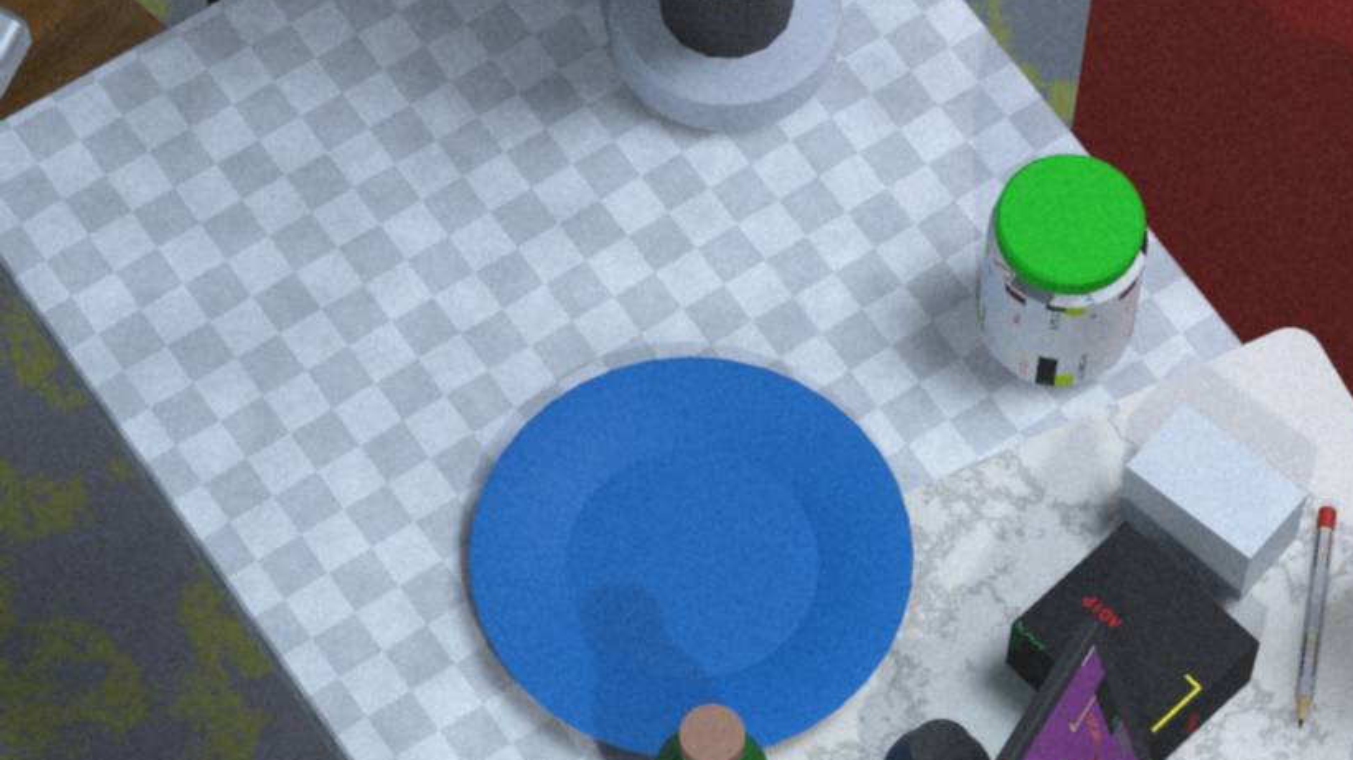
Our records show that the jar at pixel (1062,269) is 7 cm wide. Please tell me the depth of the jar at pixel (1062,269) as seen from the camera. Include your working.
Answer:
Real span ≈ 7.0 cm (your figure)
Endpoints: (985, 258), (1141, 281)
Apparent span = √((1141 - 985)² + (281 - 258)²) = 158 px
Focal length ≈ 5120 px
Distance from the camera = focal length · real span / apparent span = 5120 · 7.0 / 158 = 226.8 cm
